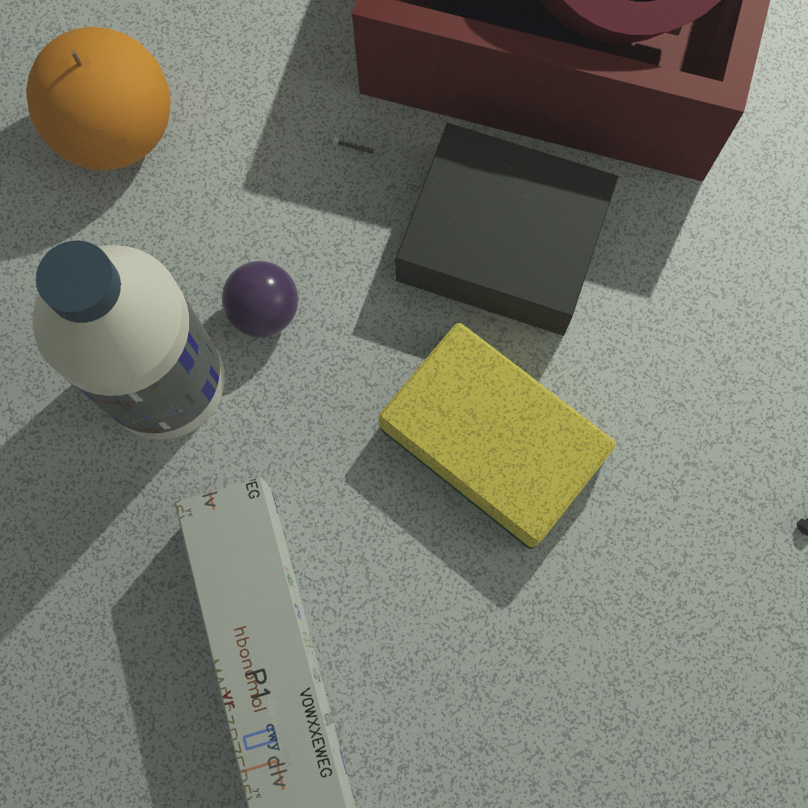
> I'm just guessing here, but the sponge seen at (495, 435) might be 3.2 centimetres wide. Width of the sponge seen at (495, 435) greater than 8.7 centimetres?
Nope.
